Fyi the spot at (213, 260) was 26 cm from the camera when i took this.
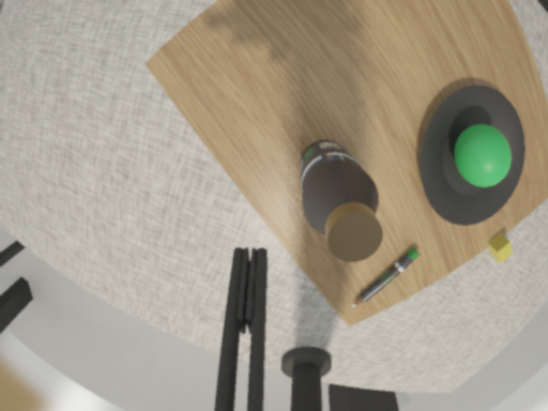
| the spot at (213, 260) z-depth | 26 cm |
